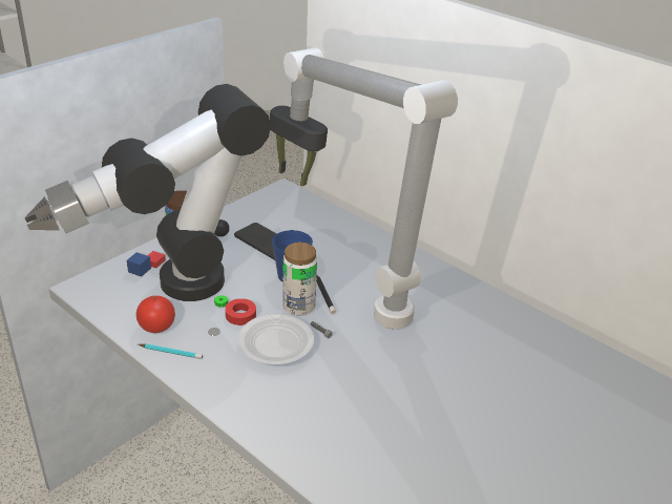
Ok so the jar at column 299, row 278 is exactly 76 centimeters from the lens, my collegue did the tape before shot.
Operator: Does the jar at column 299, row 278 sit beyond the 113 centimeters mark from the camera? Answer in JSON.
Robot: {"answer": false}
